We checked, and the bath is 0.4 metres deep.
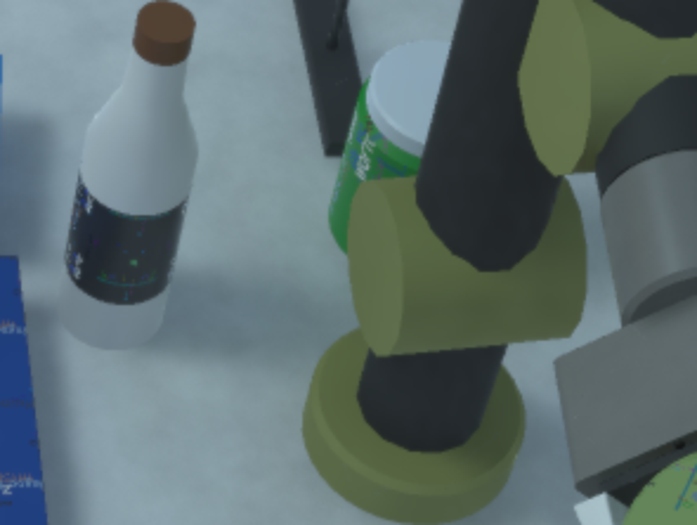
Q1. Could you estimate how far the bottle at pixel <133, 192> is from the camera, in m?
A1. 1.64 metres.

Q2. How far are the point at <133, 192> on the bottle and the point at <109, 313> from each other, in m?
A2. 0.1 metres.

